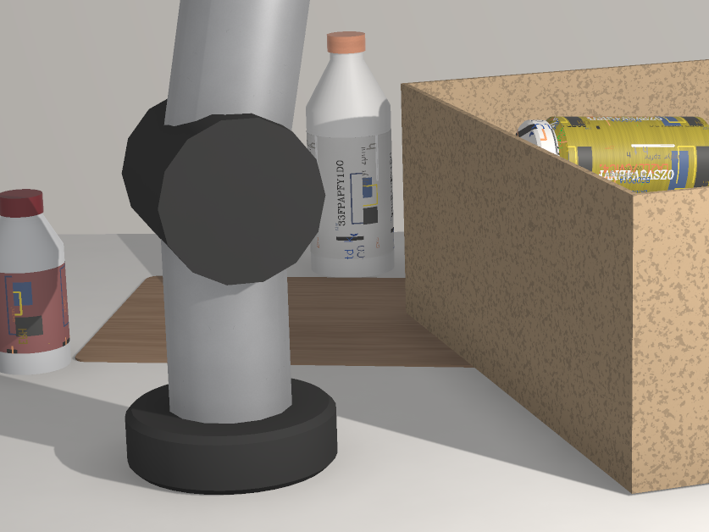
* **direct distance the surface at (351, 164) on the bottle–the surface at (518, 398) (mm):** 354
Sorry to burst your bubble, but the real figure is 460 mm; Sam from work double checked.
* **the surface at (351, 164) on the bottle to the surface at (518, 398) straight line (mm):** 460
